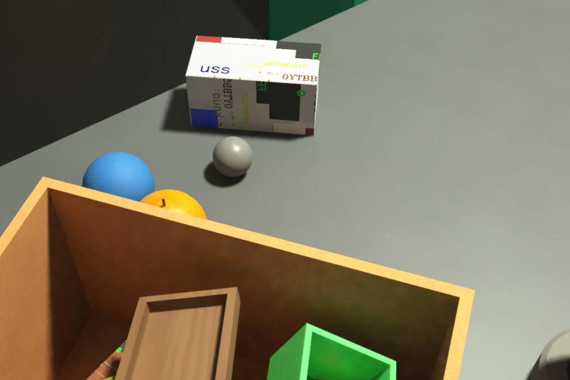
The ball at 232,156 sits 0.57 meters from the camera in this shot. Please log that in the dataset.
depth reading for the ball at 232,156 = 0.57 meters
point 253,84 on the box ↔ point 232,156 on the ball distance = 0.062 meters
